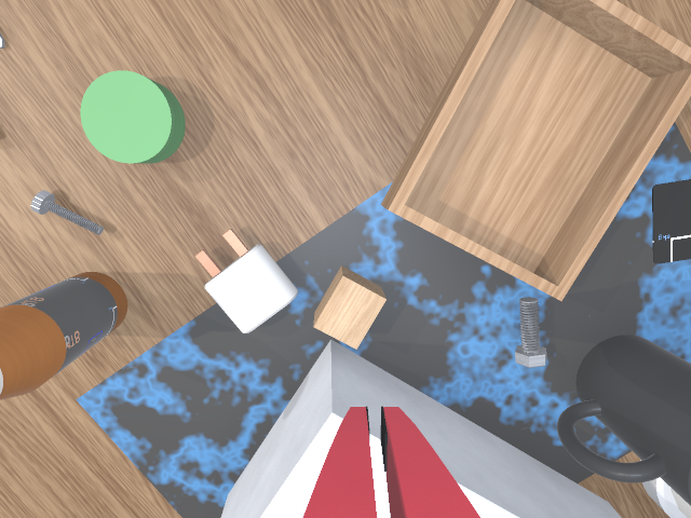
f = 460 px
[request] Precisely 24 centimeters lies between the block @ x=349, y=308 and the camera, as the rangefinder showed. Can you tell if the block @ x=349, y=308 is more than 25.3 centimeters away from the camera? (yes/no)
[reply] No
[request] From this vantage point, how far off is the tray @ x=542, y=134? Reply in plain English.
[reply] 24.9 centimeters.
